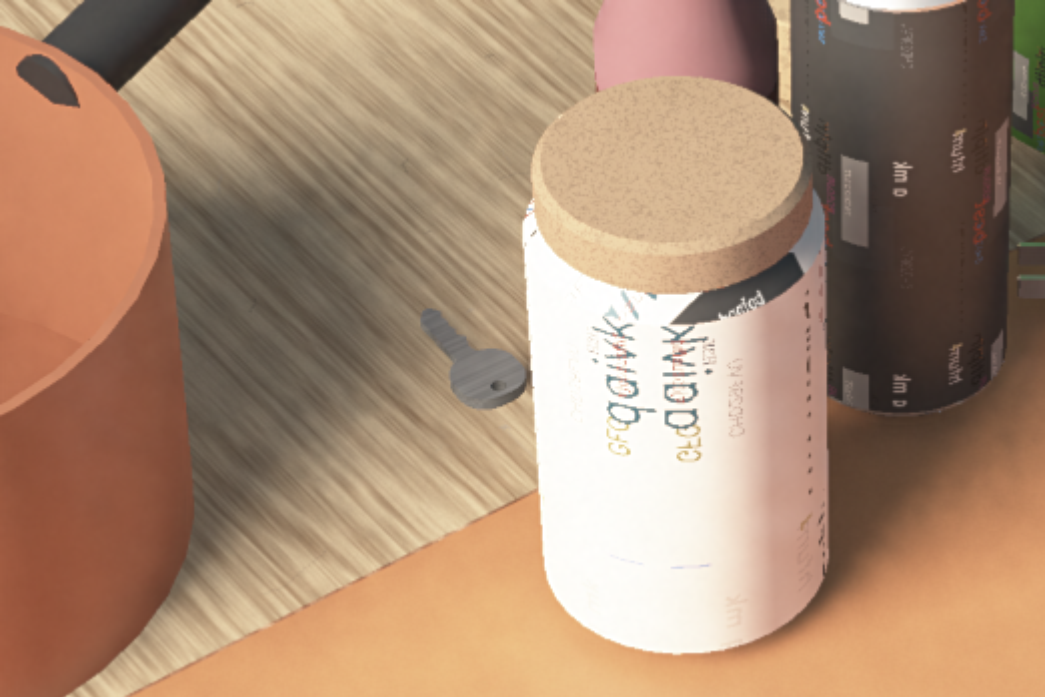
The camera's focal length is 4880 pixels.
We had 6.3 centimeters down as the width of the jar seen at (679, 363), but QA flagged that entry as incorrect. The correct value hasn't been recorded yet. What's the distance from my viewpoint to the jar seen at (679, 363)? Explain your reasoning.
True size ≈ 6.7 cm
Edge pixels: (534, 367), (826, 361)
Size in the image = sqrt((826 - 534)^2 + (367 - 361)^2) = 292 px
Distance from the camera = focal length * true size / size in the image = 4880 * 6.7 / 292 = 112.0 cm
